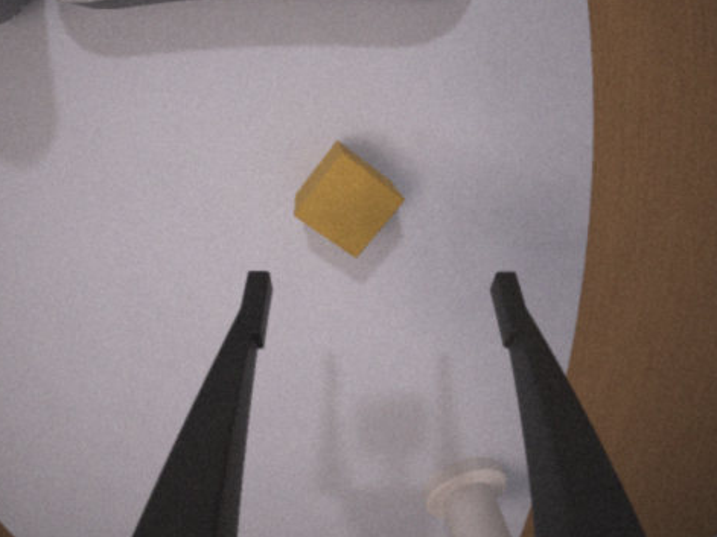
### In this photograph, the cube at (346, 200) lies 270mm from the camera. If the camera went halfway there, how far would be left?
135mm

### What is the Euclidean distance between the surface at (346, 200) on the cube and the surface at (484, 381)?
257mm

